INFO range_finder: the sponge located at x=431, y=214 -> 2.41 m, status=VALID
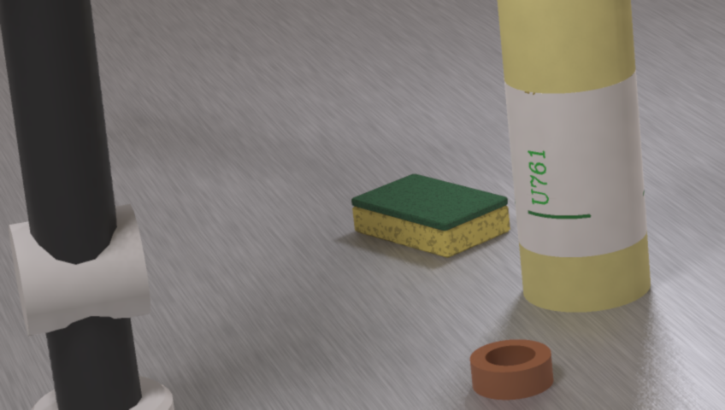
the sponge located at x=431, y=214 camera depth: 2.41 m.
